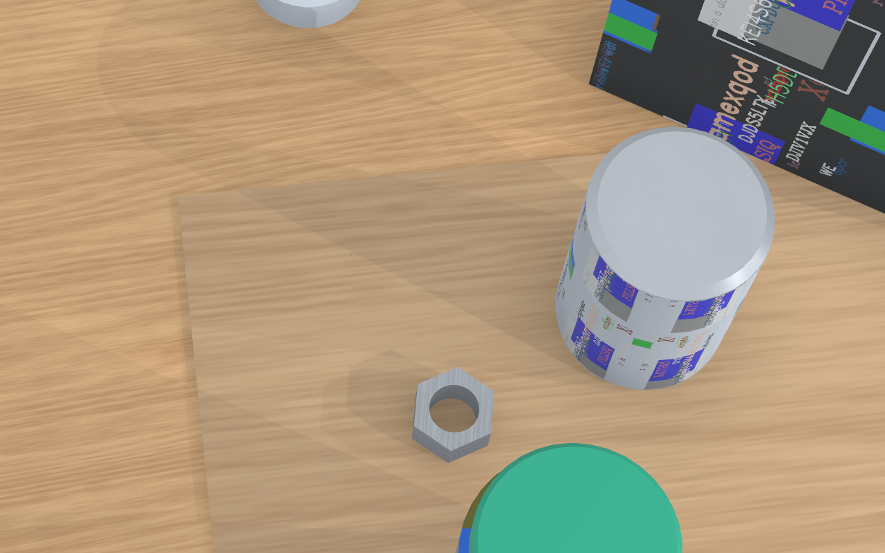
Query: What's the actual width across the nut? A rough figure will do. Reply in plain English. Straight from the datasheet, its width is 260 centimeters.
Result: I think there's been a mix-up: it looks like 3 centimeters, not 260 centimeters.
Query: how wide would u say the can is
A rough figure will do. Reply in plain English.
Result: I'd estimate 7 centimeters.
